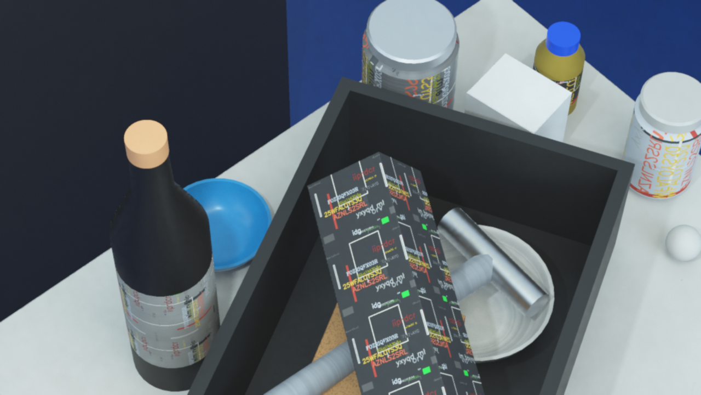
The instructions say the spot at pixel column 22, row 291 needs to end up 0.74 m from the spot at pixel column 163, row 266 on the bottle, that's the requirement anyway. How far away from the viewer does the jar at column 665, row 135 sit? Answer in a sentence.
The jar at column 665, row 135 sits 1.44 m from the camera.
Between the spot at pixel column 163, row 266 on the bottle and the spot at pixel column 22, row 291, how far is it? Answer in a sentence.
The segment joining the spot at pixel column 163, row 266 on the bottle and the spot at pixel column 22, row 291 has a length of 0.91 m.
